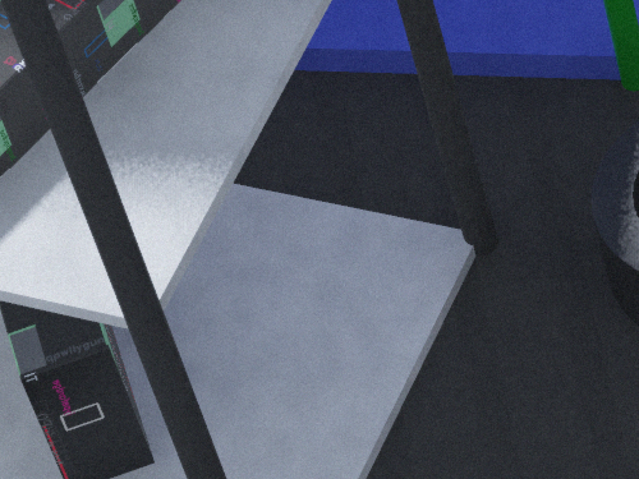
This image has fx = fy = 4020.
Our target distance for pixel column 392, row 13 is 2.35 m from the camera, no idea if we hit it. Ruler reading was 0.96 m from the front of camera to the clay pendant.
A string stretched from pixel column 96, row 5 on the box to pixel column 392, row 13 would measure 0.35 m.
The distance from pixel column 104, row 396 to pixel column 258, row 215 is 0.17 m.
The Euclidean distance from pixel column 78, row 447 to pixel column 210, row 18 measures 0.24 m.
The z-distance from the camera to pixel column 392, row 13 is 1.99 m.
